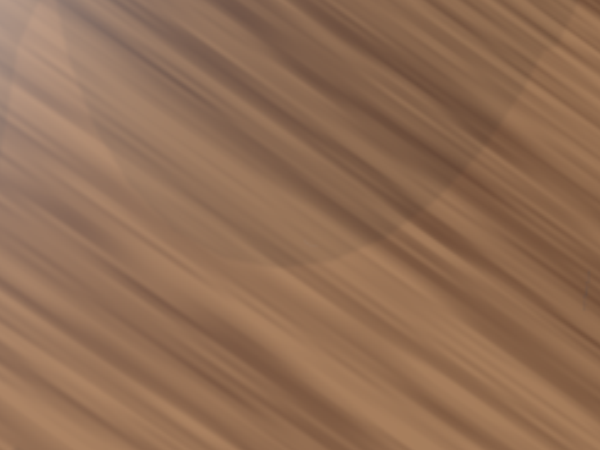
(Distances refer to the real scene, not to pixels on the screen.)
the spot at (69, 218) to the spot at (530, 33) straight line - 10 cm
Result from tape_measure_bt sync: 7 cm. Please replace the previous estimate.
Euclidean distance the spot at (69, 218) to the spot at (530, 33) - 7 cm
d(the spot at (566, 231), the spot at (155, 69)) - 6 cm
